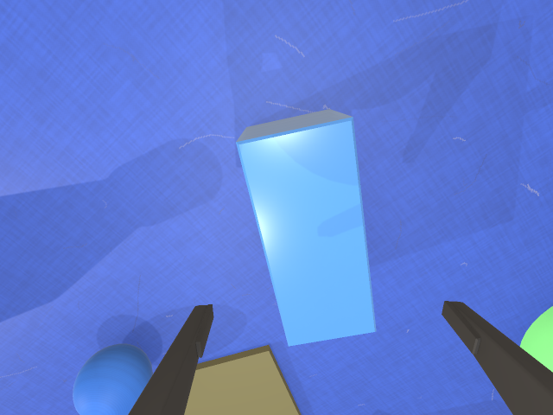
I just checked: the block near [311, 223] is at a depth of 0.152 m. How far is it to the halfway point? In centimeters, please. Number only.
7.6
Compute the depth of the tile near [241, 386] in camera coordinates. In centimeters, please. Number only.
27.5
